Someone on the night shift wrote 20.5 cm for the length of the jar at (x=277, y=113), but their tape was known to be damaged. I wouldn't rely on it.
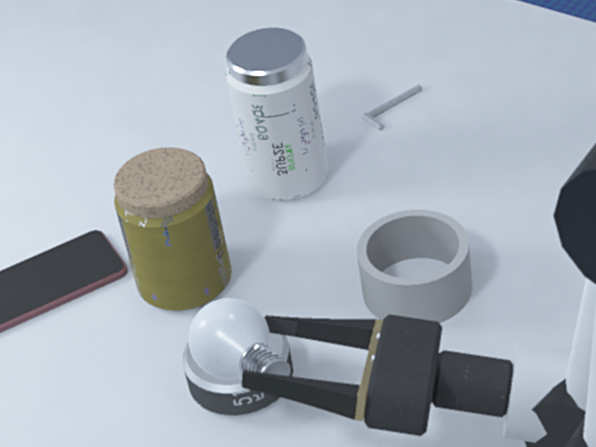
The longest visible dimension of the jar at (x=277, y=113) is 15.4 cm.
